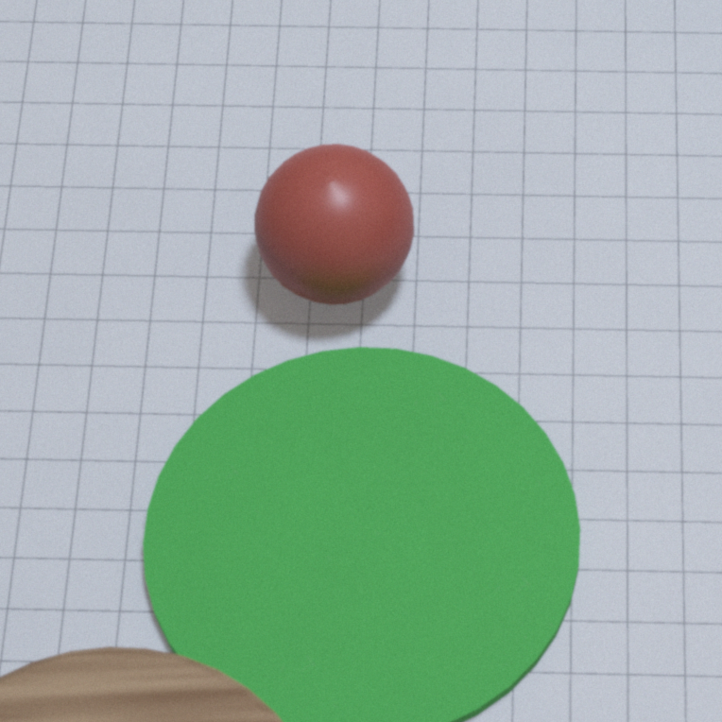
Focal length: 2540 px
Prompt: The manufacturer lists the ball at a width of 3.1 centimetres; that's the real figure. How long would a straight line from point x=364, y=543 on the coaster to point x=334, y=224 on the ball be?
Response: Between point x=364, y=543 on the coaster and point x=334, y=224 on the ball, the distance is 6.1 centimetres.

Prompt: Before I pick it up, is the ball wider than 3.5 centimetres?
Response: no

